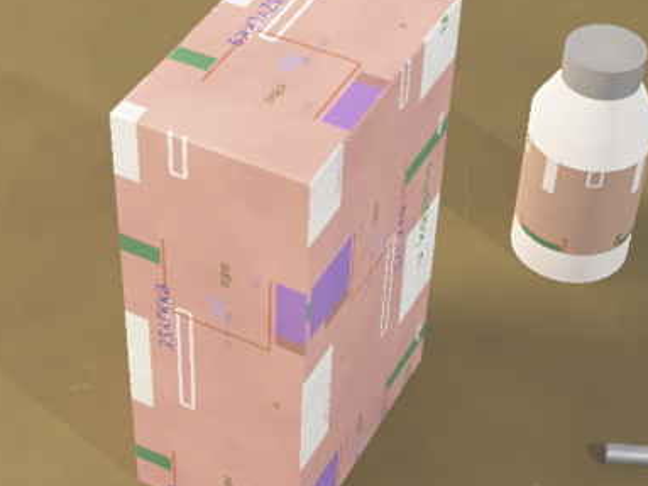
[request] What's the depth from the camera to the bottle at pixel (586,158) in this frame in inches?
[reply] The bottle at pixel (586,158) has a depth from the camera of 23 in.
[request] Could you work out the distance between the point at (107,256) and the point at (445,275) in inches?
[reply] In the real scene, the point at (107,256) and the point at (445,275) are separated by 5.4 in, point to point.
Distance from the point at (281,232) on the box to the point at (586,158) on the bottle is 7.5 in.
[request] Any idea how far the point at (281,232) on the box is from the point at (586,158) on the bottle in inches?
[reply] A straight line from the point at (281,232) on the box to the point at (586,158) on the bottle would be 7.5 in long.
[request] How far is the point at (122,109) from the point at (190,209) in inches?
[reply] The distance from the point at (122,109) to the point at (190,209) is 1.4 in.
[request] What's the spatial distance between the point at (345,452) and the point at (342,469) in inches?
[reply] The distance from the point at (345,452) to the point at (342,469) is 0.3 in.
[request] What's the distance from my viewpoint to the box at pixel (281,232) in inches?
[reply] The distance between the lens and the box at pixel (281,232) is 17 in.
